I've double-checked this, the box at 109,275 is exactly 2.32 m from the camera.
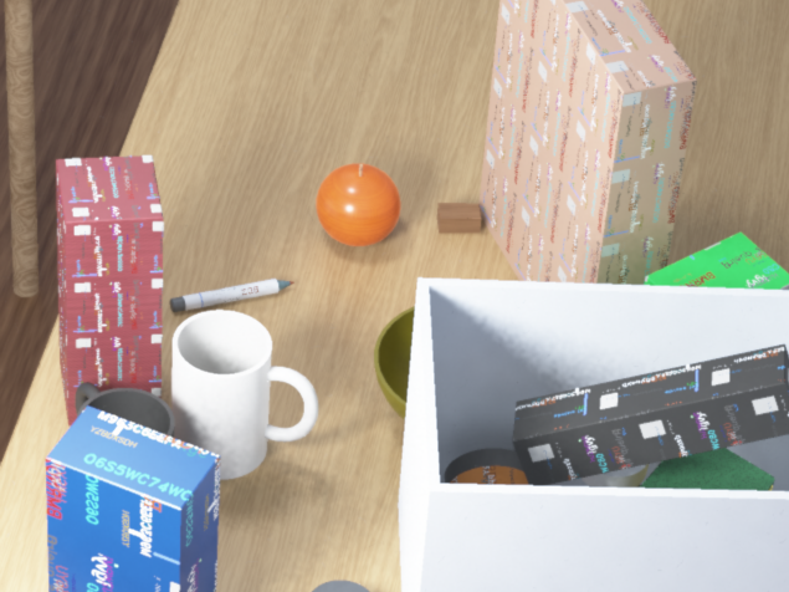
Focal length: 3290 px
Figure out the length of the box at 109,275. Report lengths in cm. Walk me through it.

Distance = 232.0 cm (from the question)
Edges: (108, 157), (112, 389)
Apparent size = √((112 - 108)² + (389 - 157)²) = 232 px
True size = distance · apparent size / focal length = 232.0 · 232 / 3290 = 16.4 cm
